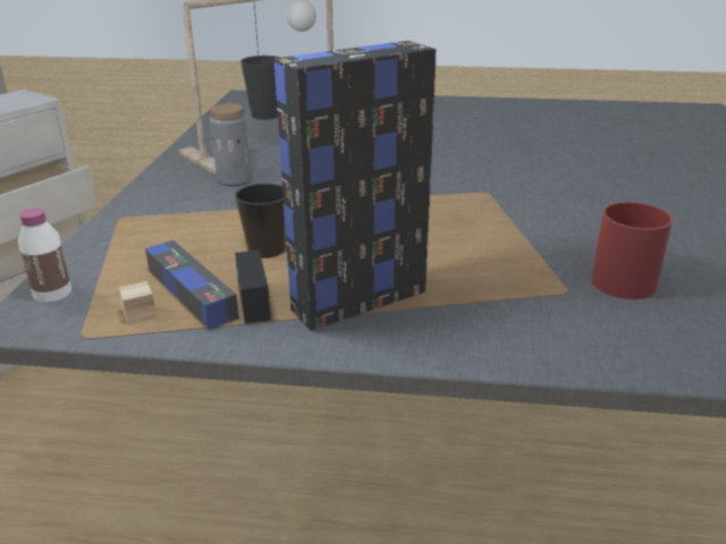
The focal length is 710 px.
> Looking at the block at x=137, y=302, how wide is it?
About 0.038 meters across.
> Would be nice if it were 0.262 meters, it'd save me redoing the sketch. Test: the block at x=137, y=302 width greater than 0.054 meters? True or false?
false
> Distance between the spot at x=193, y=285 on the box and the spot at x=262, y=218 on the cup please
It comes to 0.156 meters.
